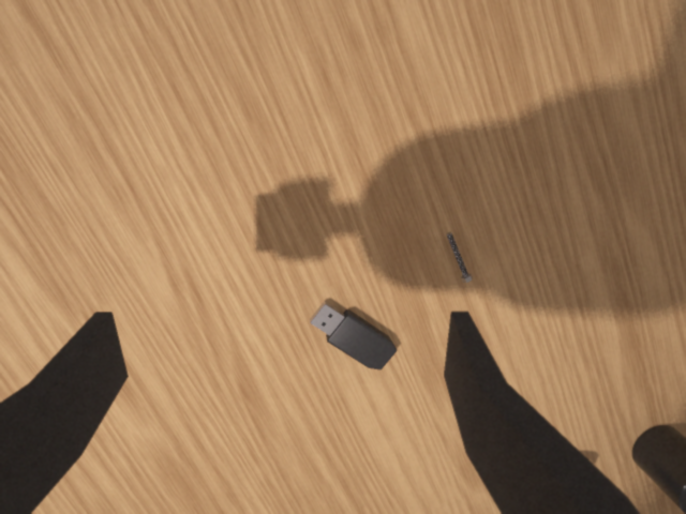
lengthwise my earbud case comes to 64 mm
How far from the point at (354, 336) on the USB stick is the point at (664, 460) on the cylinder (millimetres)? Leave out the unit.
186

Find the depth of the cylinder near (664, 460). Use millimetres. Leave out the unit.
266

